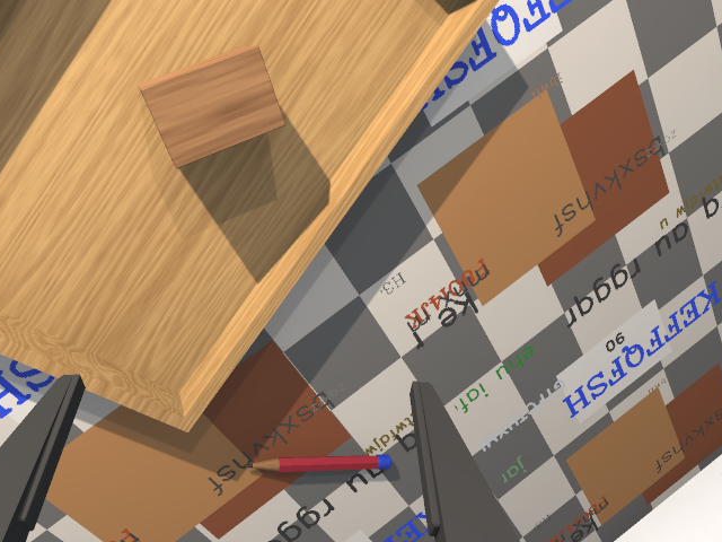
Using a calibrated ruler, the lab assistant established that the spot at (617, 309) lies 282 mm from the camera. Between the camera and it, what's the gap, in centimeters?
28.2 centimetres
